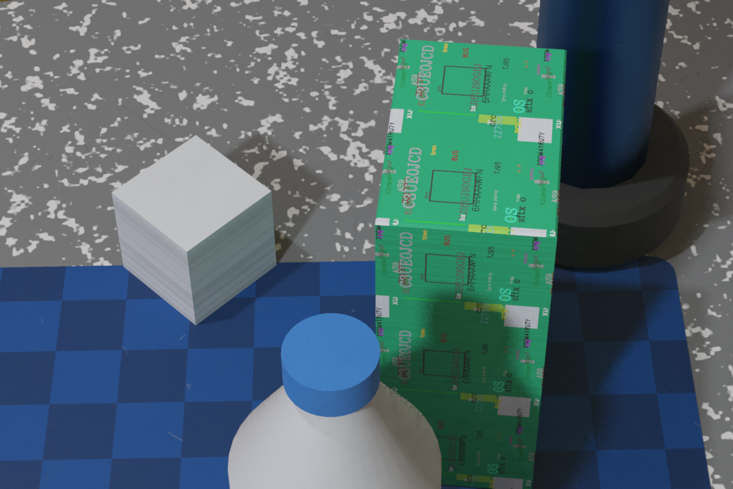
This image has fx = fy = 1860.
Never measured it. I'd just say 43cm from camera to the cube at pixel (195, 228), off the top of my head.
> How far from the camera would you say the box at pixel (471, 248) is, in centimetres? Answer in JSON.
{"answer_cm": 65.1}
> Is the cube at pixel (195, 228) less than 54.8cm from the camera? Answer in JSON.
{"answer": false}
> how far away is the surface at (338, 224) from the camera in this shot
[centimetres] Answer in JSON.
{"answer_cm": 85.8}
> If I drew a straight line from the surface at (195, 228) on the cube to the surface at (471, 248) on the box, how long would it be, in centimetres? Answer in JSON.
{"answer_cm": 17.7}
